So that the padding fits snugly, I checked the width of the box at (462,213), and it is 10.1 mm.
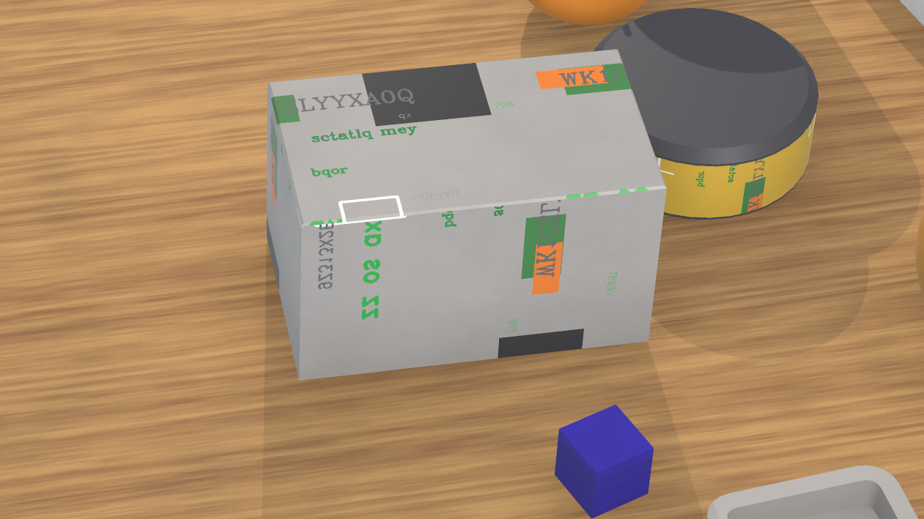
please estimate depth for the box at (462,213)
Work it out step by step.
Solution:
10.1 mm can't be right, so I'll go by the picture.
Physical span ≈ 10.1 cm
Endpoints: (452, 65), (480, 360)
Span in the image = √((480 − 452)² + (360 − 65)²) = 296 px
Focal length ≈ 3340 px
Distance from the camera = focal length × physical span / span in the image = 3340 × 10.1 / 296 = 114.0 cm
